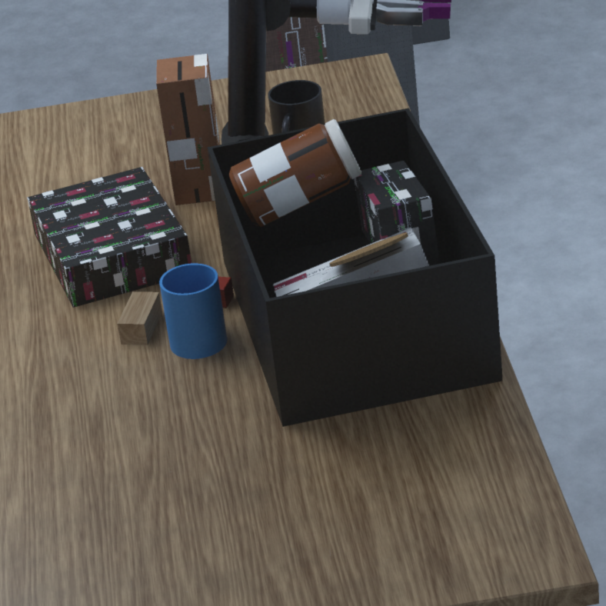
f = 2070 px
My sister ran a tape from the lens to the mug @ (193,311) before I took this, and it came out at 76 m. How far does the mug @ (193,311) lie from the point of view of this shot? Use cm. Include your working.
76 m can't be right, so I'll go by the picture.
Real span ≈ 6.8 cm
Edge pixels: (165, 315), (221, 307)
Span in pixels = √((221 - 165)² + (315 - 307)²) = 57 px
Depth = focal length · real span / span in pixels = 2070 · 6.8 / 57 = 246.9 cm
